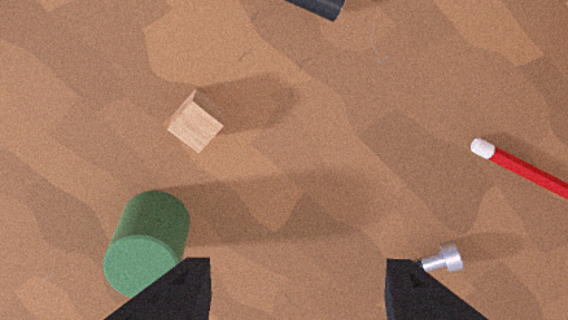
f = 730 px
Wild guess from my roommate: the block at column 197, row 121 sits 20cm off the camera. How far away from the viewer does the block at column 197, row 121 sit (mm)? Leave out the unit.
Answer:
324
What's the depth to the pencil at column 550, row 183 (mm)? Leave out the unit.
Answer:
350
